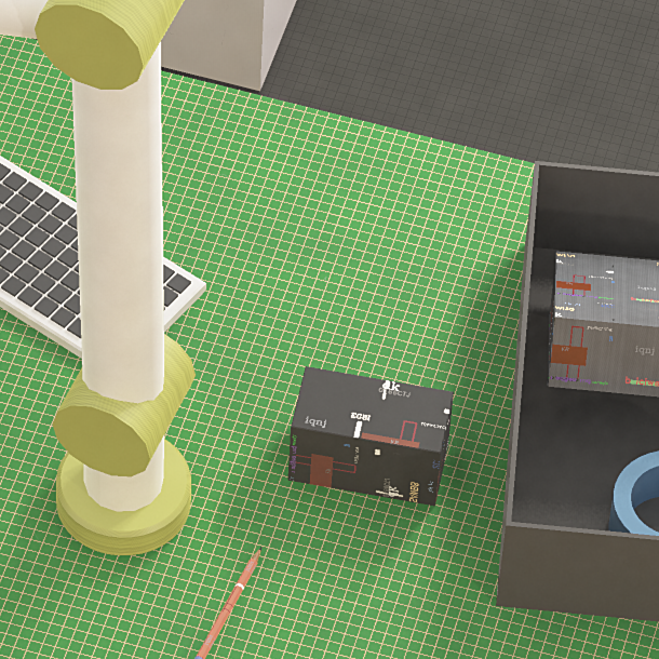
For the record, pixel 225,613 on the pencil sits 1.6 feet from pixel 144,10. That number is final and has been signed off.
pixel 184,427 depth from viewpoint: 9.4 feet.
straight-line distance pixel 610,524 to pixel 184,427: 0.9 feet.
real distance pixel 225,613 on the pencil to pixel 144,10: 1.6 feet.
